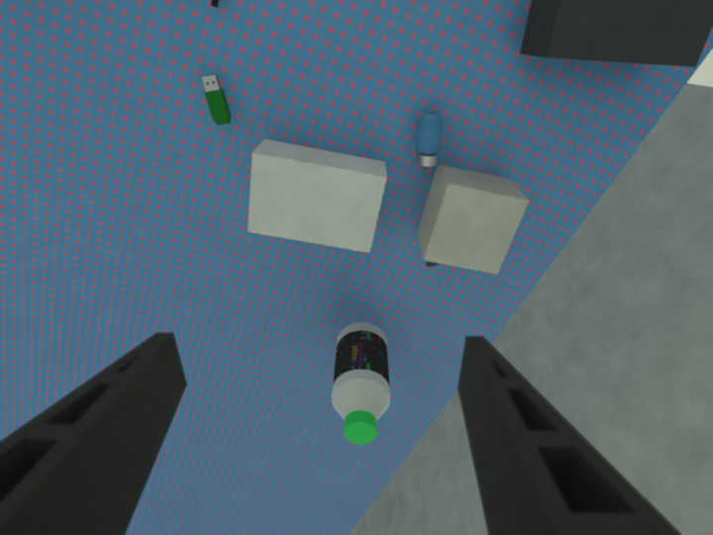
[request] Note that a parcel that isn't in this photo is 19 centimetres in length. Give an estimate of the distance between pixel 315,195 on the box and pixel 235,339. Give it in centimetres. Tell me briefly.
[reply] Around 23 centimetres, point to point.
